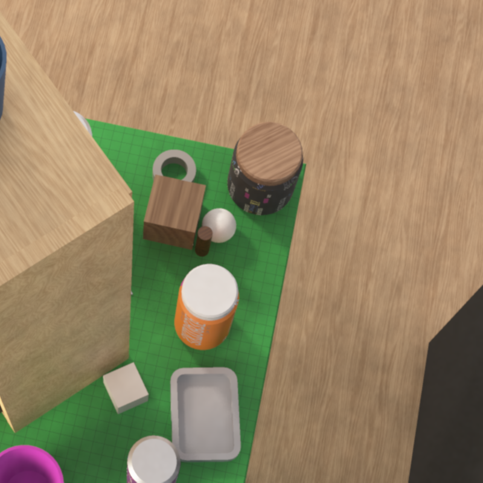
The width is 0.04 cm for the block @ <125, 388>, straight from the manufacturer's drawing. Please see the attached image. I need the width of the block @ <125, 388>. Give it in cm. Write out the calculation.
0.04 cm can't be right, so I'll go by the picture.
Distance from the camera ≈ 134.9 cm
Endpoints: (110, 395), (141, 381)
Size in pixels = √((141 − 110)² + (395 − 381)²) = 34 px
Focal length ≈ 1220 px
Actual size = distance from the camera × size in pixels ÷ focal length = 134.9 × 34 ÷ 1220 = 3.8 cm
